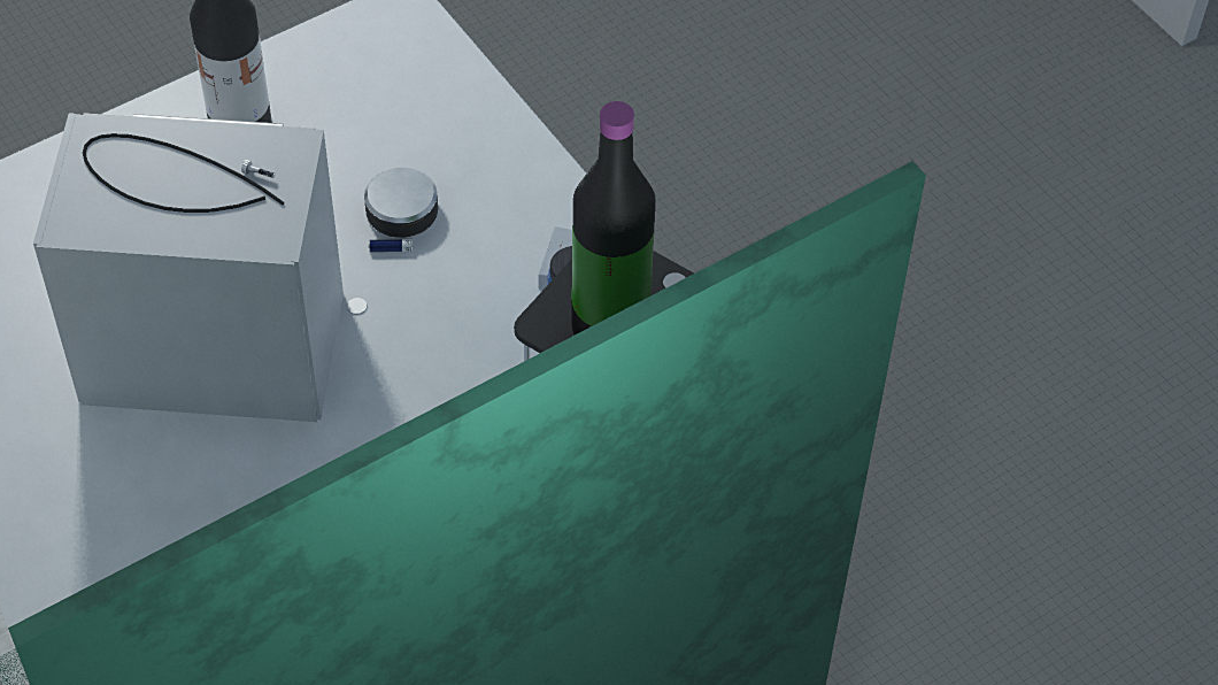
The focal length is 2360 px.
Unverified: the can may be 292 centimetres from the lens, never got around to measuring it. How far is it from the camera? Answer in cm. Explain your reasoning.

True span ≈ 8.4 cm
Opposite edges: (364, 202), (437, 202)
Span in the image = 437 - 364 = 73 px
Distance = focal length * true span / span in the image = 2360 * 8.4 / 73 = 271.6 cm
